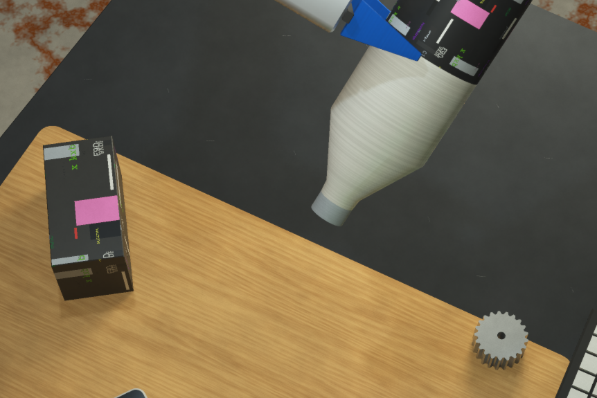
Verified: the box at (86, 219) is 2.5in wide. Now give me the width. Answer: 2.5in
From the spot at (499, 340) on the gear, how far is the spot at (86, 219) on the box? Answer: approx. 13.7in
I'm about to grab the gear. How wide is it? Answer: approx. 1.7in
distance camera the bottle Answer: approx. 33.7in
